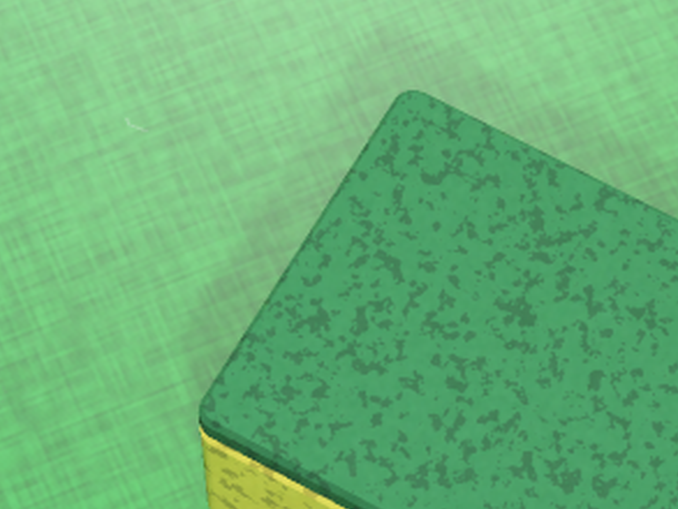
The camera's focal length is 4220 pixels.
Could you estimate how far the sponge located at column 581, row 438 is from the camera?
671 mm

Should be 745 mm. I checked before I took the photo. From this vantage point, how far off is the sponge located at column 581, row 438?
745 mm

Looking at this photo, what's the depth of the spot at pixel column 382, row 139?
771 mm

